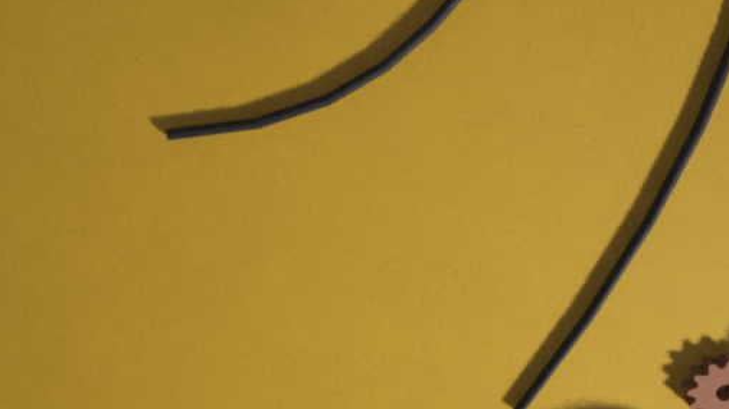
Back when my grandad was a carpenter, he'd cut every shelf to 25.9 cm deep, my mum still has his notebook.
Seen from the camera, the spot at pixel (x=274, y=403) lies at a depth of 41 cm.
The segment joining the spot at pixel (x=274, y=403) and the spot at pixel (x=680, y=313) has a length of 24.1 cm.
